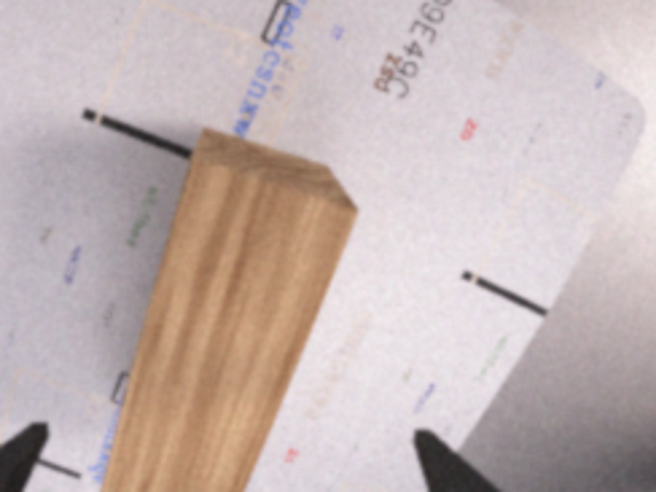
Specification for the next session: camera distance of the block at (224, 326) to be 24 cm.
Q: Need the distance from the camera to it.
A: about 18.7 cm
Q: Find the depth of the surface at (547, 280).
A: about 27.4 cm
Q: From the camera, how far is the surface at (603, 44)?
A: about 24.2 cm
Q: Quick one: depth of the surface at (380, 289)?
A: about 26.4 cm
